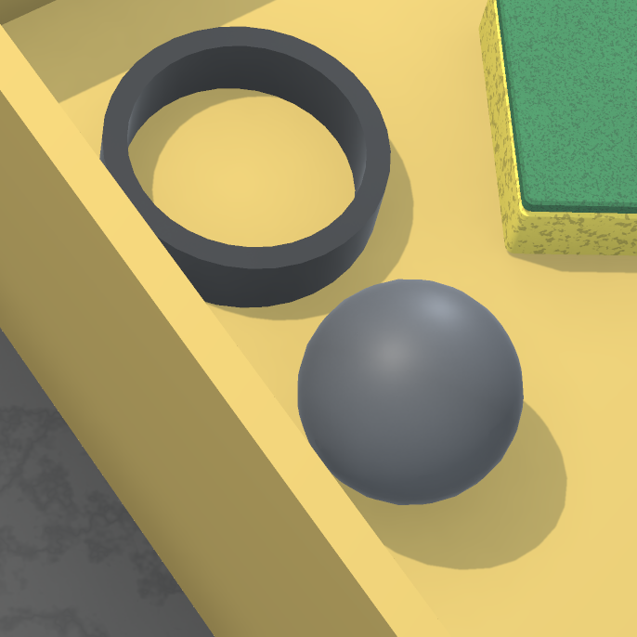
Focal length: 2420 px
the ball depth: 68 centimetres
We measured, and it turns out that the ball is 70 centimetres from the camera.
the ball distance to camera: 70 centimetres
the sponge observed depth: 80 centimetres
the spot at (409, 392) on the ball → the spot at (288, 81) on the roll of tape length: 16 centimetres
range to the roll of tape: 81 centimetres
